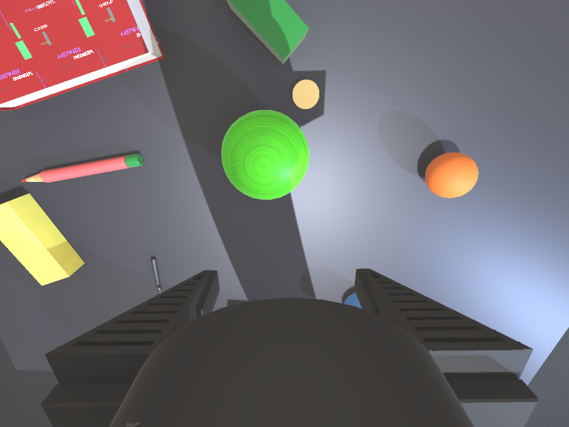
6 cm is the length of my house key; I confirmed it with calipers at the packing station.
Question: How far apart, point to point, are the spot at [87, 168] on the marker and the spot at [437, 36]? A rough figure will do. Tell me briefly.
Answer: My estimate is 33 cm.

